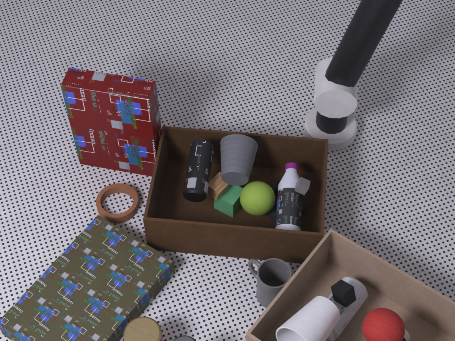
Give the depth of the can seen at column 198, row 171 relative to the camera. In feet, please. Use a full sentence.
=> Relative to the camera, the can seen at column 198, row 171 sits at a depth of 5.9 ft.
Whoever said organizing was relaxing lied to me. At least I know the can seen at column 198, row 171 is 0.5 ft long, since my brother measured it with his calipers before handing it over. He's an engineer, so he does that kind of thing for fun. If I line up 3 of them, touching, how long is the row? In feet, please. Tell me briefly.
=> That would be 1.5 ft.
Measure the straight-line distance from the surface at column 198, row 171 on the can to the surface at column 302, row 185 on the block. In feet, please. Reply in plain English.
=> Straight-line distance, the surface at column 198, row 171 on the can to the surface at column 302, row 185 on the block: 0.8 ft.
